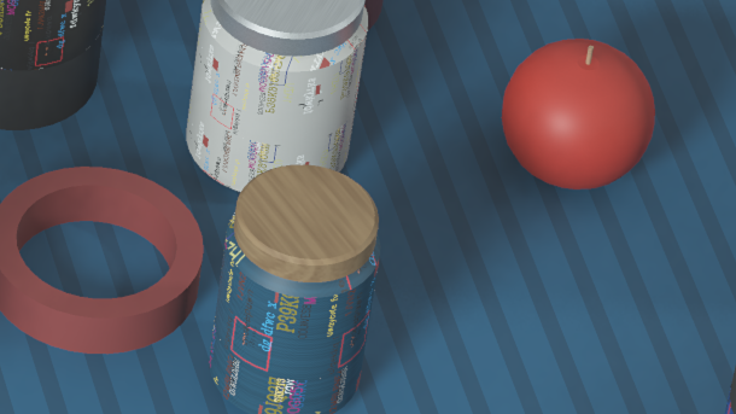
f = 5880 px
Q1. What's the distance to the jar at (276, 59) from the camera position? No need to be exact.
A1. 278 centimeters

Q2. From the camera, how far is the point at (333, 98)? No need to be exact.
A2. 281 centimeters

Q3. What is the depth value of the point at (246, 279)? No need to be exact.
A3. 268 centimeters

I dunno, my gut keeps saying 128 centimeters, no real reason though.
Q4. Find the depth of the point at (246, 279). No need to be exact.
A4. 268 centimeters

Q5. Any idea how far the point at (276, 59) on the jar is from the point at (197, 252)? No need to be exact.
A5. 10 centimeters

